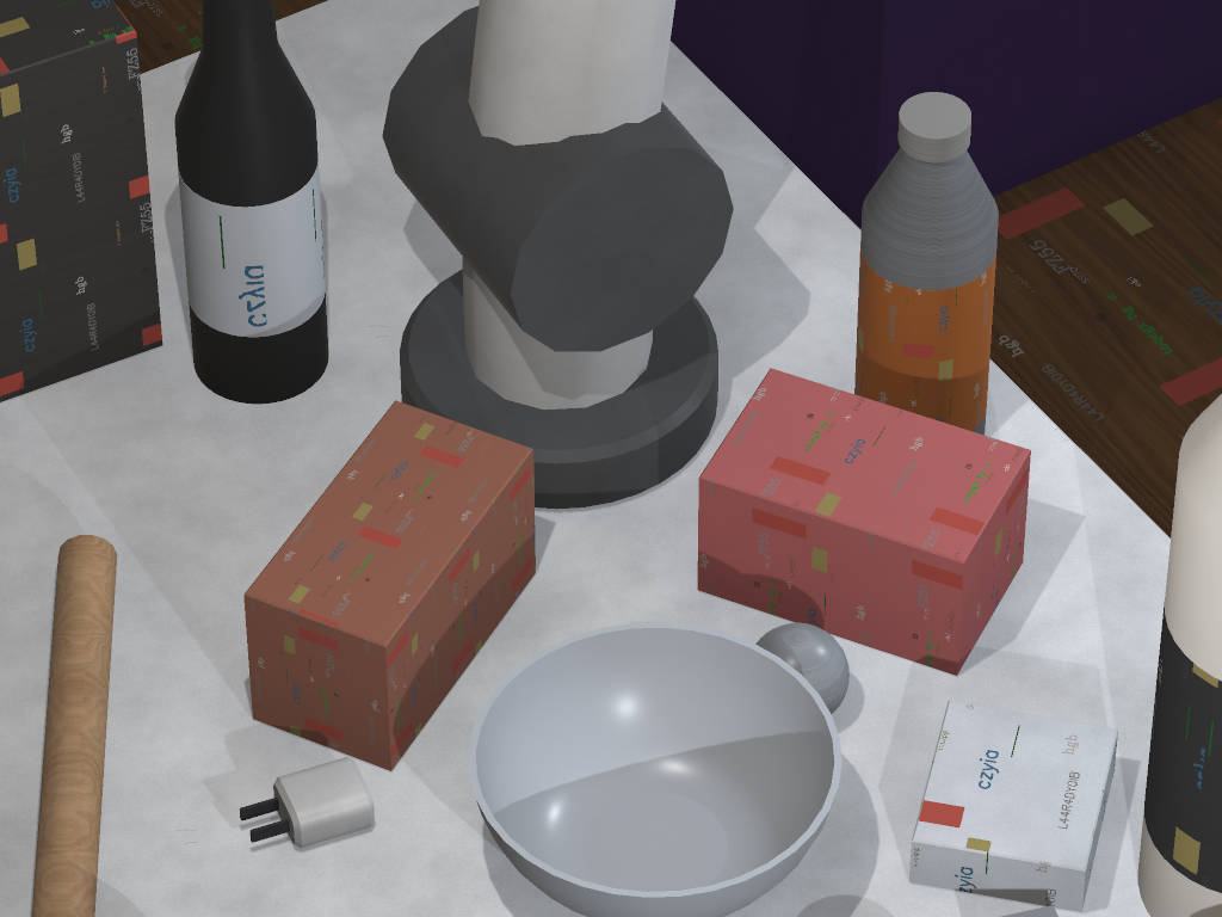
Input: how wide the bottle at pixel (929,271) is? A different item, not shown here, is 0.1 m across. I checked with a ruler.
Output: 0.06 m
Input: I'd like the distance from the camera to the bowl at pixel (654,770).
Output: 2.17 m
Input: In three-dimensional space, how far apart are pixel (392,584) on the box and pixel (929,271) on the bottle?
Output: 0.27 m
